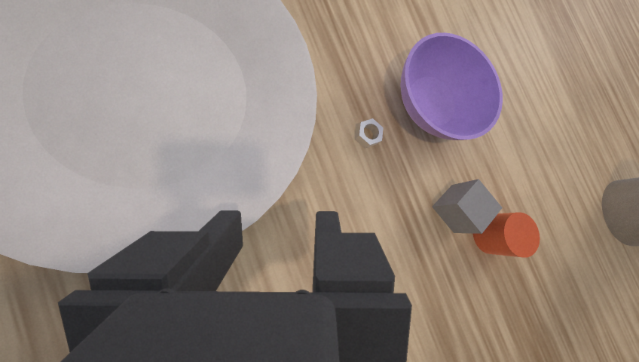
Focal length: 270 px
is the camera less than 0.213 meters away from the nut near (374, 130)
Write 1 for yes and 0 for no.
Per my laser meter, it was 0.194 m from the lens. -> 1
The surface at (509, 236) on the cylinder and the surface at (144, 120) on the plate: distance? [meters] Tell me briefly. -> Straight line: 0.239 meters.
